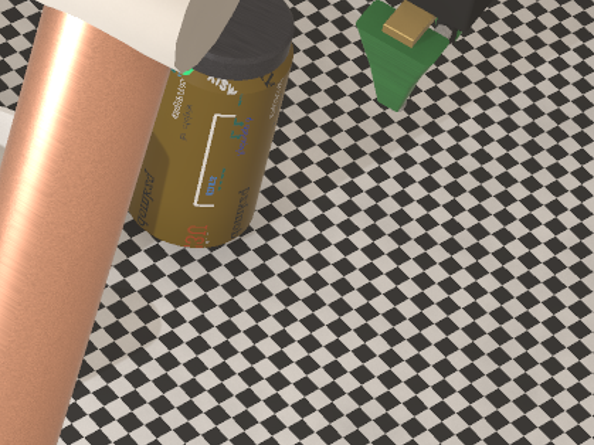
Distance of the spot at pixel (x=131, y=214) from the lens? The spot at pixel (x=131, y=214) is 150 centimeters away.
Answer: 150 centimeters
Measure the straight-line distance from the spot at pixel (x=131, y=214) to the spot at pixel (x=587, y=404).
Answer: about 25.2 centimeters
